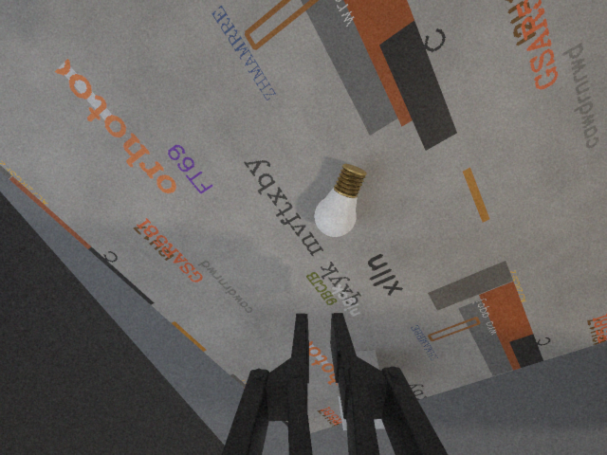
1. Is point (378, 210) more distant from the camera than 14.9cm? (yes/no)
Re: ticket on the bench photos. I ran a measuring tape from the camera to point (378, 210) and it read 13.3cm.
No
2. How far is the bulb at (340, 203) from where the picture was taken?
11.5cm
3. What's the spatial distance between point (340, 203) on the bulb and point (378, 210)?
2.7cm
